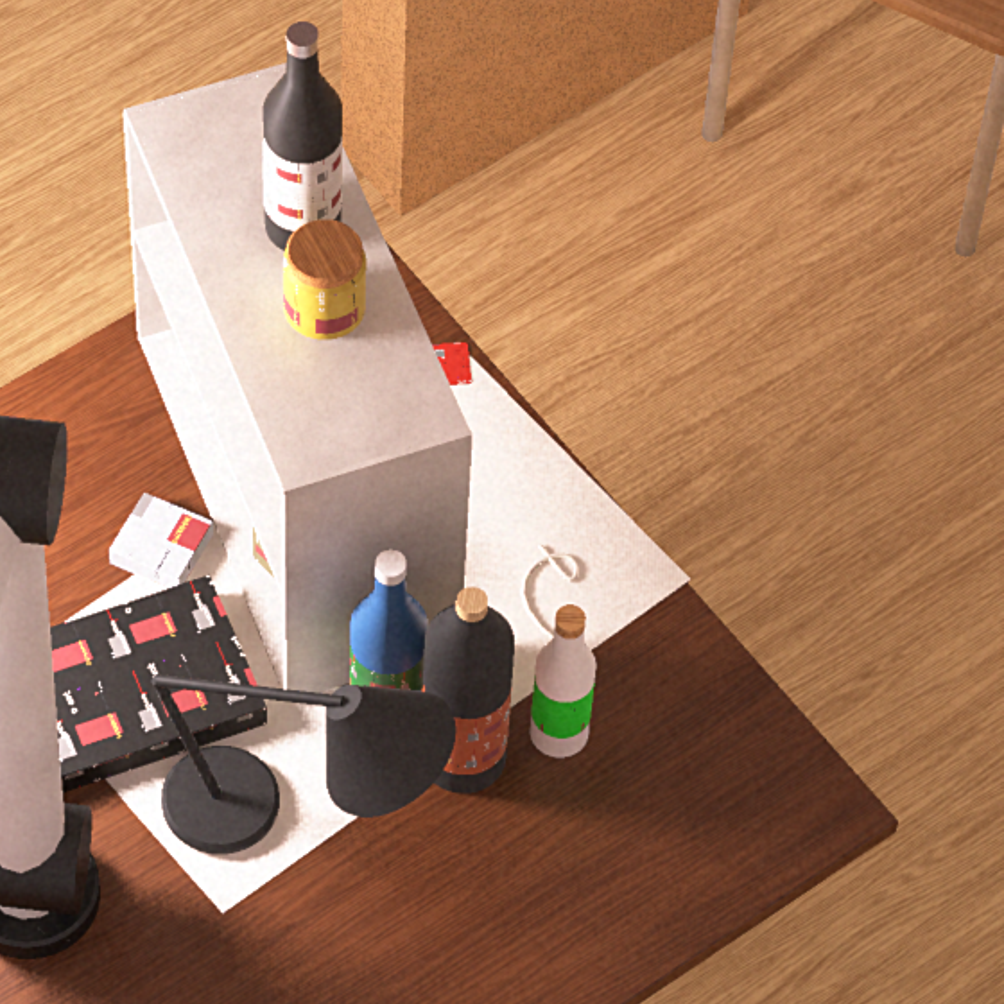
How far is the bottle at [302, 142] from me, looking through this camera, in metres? 4.04 m.
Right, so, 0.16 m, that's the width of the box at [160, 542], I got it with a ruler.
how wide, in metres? 0.16 m.
